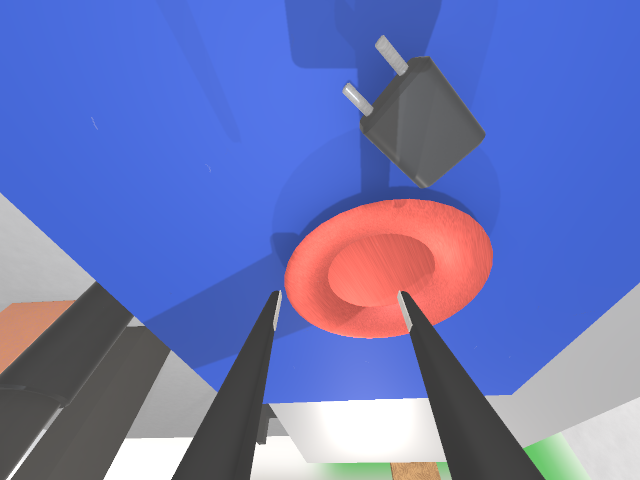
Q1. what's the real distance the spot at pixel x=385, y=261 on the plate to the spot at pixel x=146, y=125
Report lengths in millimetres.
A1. 164 mm

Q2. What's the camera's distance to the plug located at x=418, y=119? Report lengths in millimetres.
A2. 94 mm

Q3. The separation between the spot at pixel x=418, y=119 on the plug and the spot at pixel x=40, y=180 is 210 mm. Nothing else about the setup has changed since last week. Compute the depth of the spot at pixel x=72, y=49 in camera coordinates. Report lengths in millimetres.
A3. 96 mm

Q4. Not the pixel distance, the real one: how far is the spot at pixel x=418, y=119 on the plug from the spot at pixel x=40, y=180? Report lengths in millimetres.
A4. 210 mm

